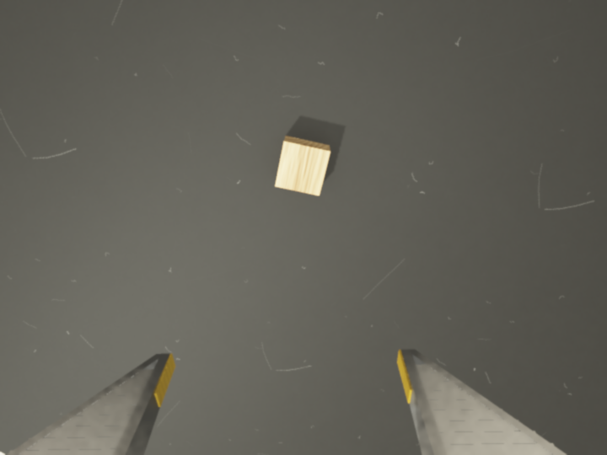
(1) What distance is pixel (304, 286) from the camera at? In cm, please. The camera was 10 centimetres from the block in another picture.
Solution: roughly 36.1 centimeters
